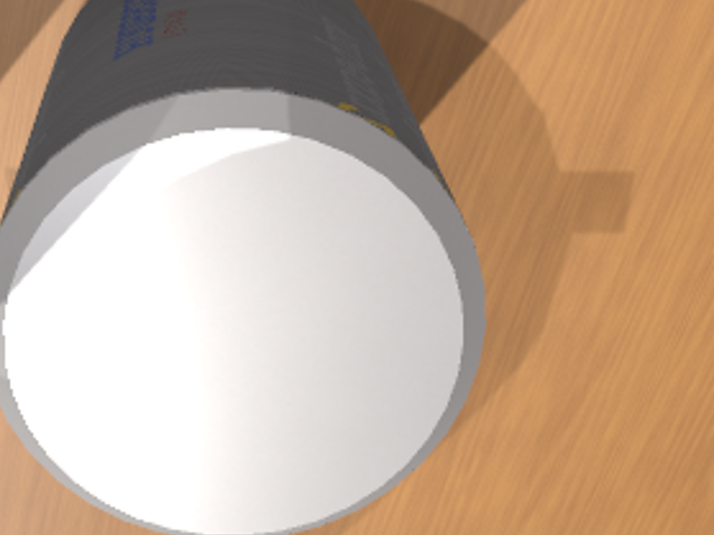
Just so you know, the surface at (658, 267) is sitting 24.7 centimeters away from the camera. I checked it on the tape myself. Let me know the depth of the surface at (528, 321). 24.9 centimeters
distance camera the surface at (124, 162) 13.5 centimeters
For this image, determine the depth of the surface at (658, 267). 24.7 centimeters
